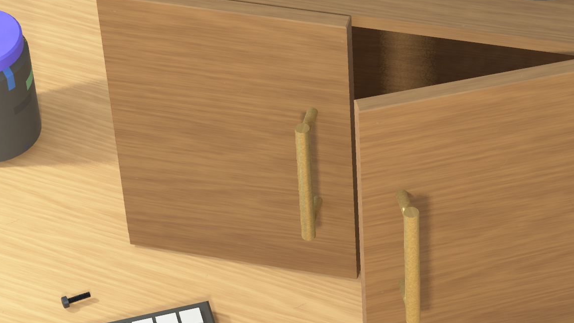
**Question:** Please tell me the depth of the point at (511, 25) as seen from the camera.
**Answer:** 1.69m

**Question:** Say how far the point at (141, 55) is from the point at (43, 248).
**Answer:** 0.24m

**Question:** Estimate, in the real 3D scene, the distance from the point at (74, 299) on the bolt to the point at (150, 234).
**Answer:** 0.08m

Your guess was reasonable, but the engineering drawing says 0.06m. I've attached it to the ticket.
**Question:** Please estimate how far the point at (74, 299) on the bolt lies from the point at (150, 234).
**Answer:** 0.06m

